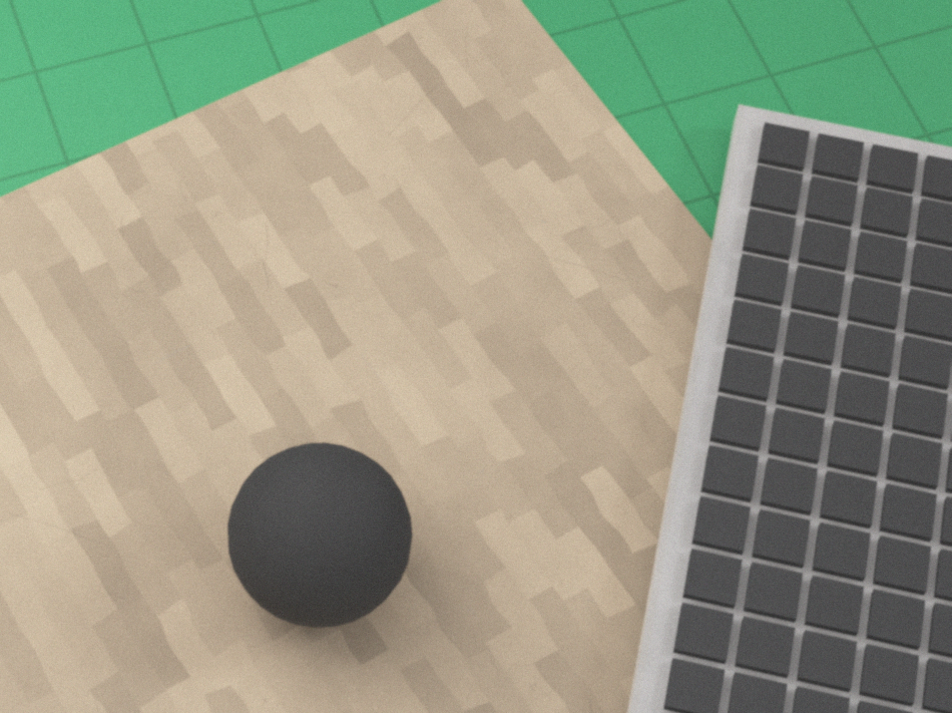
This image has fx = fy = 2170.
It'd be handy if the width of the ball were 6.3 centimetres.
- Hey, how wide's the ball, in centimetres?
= 5.5
